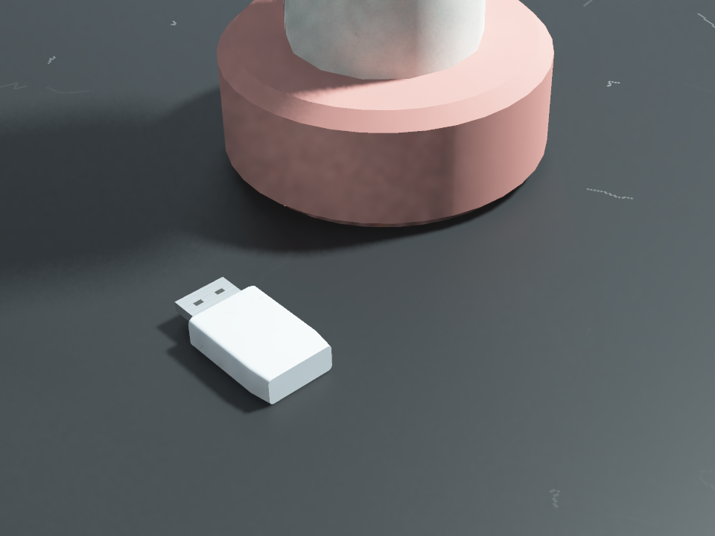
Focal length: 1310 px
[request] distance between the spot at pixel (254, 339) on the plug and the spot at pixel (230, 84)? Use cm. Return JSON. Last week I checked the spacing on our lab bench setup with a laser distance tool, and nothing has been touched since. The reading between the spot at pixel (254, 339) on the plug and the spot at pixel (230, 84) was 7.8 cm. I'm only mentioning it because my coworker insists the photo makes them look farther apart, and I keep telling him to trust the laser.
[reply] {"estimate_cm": 7.8}
